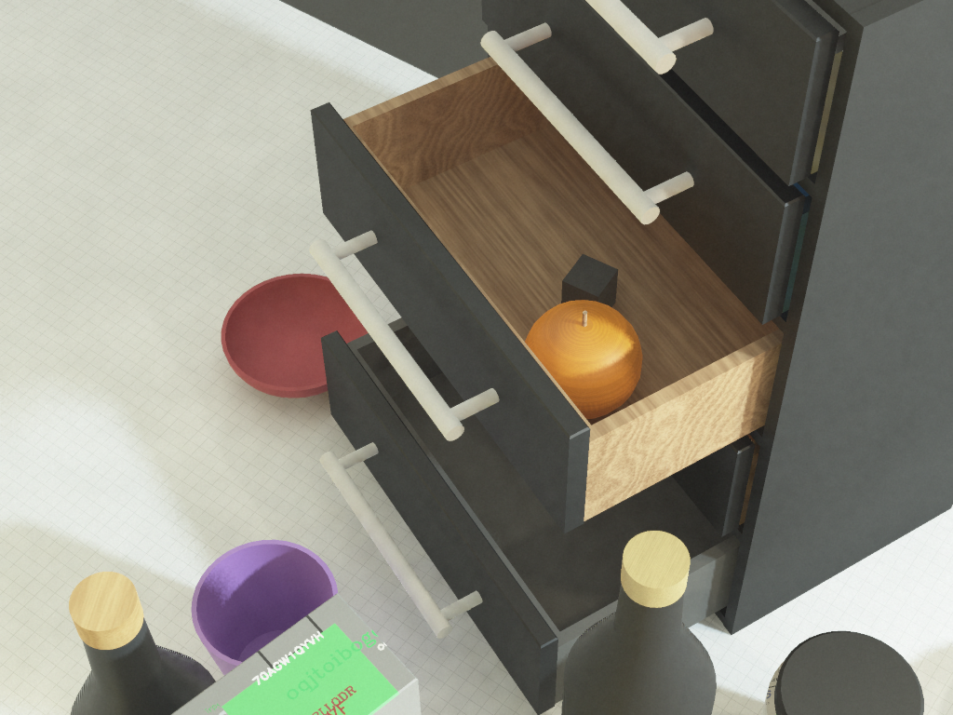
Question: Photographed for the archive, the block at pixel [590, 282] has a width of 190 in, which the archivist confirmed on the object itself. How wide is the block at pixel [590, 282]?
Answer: That 190 in doesn't fit this picture. I'd estimate 1.1 in.

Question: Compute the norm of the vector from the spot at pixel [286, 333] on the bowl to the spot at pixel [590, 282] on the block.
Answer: ~13.5 in

